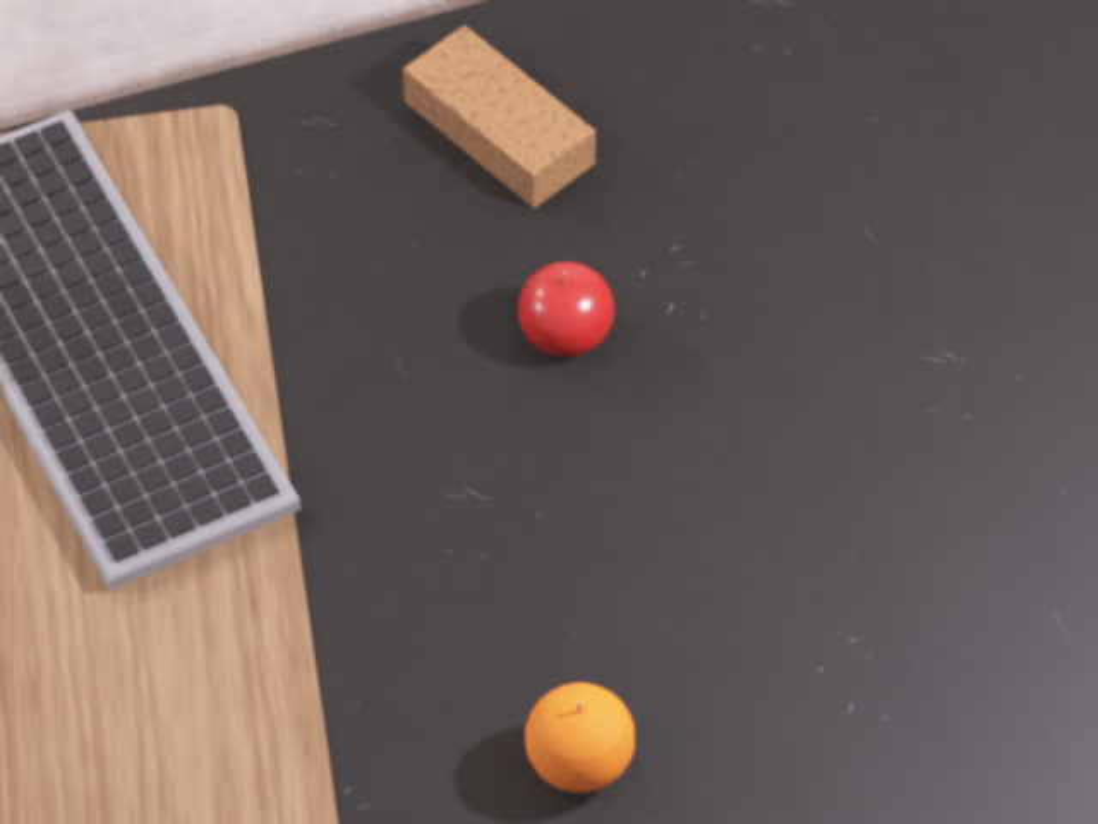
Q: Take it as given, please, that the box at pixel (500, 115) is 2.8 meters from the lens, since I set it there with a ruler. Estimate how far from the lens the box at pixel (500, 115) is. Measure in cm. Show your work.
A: Distance from the camera ≈ 280.0 cm (as stated)
There's nothing to calculate: the depth is 280.0 cm.
